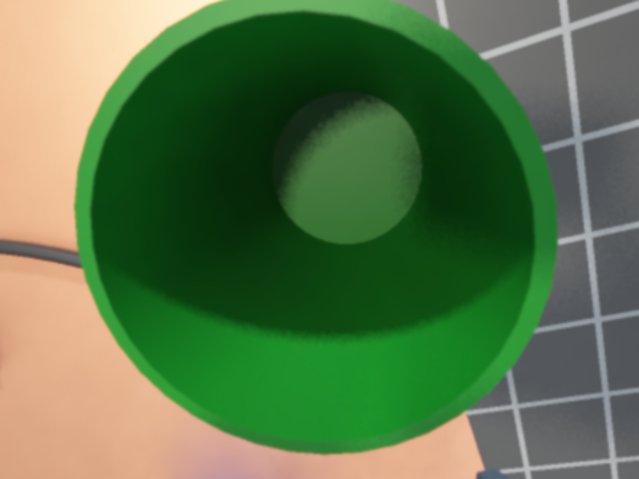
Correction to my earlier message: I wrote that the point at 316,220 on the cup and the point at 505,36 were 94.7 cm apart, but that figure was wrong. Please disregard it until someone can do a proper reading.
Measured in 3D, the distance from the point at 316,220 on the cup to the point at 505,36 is 7.7 cm.
